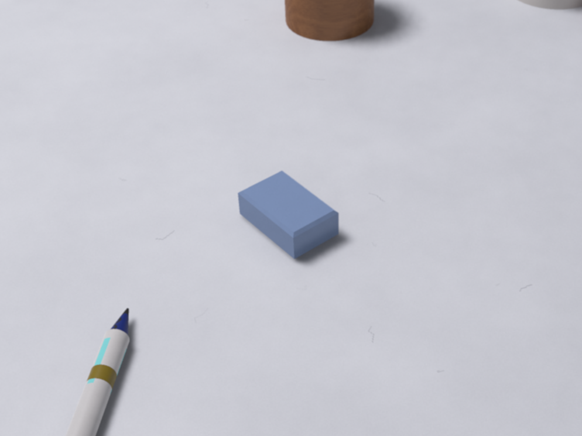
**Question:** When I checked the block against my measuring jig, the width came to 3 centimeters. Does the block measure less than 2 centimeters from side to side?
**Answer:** No

